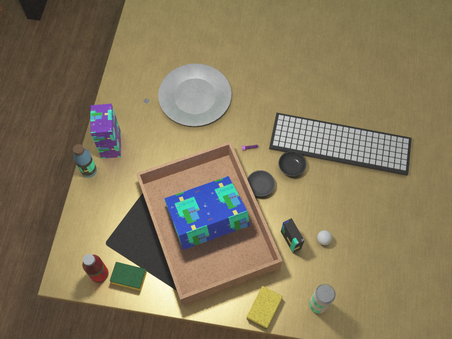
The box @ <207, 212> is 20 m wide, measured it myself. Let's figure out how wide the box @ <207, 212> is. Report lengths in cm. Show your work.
20 m can't be right, so I'll go by the picture.
Depth: about 166.5 cm
Endpoints: (173, 224), (241, 199)
Size in pixels = sqrt((241 - 173)^2 + (224 - 199)^2) = 72 px
Focal length: about 590 px
Real size = depth * size in pixels / focal length = 166.5 * 72 / 590 = 20.3 cm
